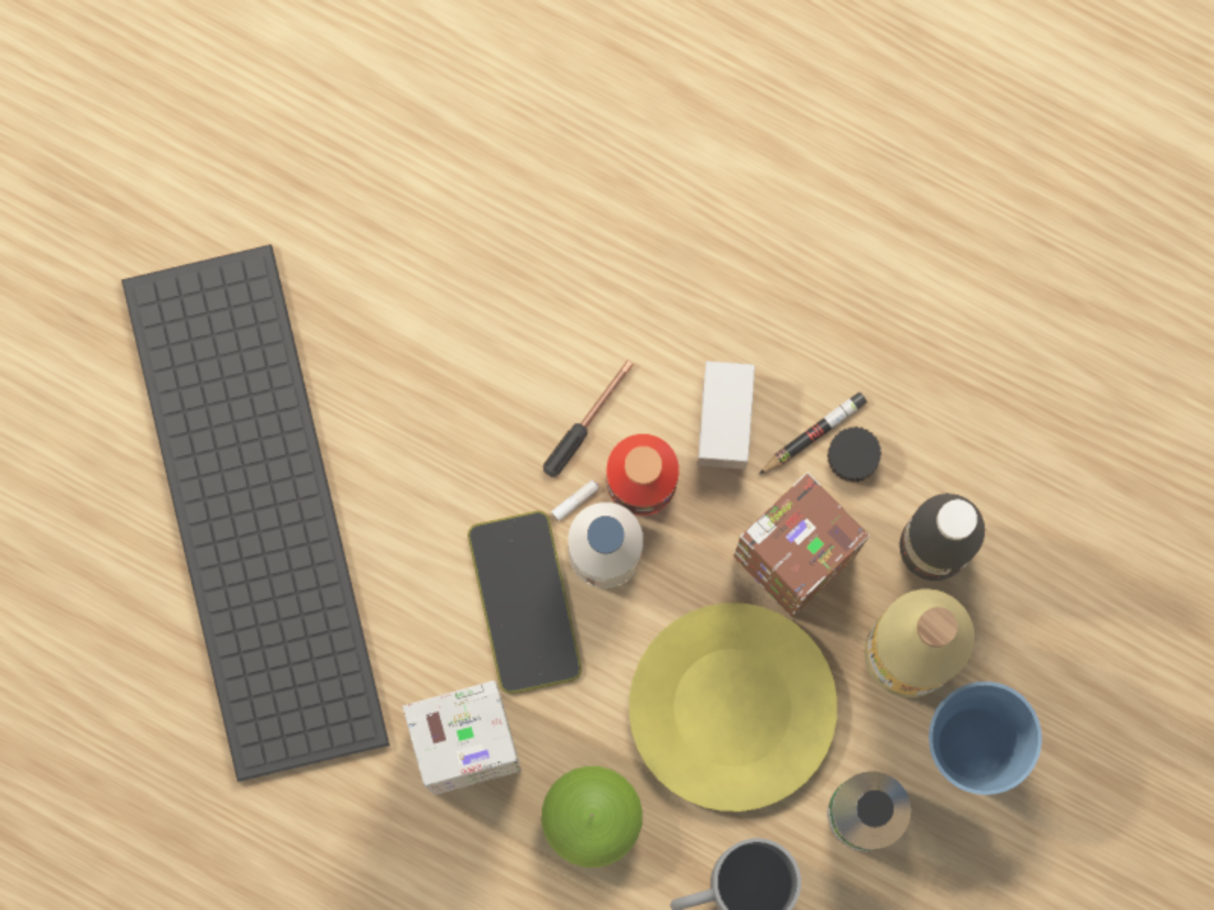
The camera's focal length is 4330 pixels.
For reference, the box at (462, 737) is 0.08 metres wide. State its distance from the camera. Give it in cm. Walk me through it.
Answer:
True size ≈ 8.0 cm (your figure)
Edges: (414, 751), (509, 725)
Size in the image = √((509 − 414)² + (751 − 725)²) = 98 px
Distance = focal length × true size / size in the image = 4330 × 8.0 / 98 = 353.5 cm
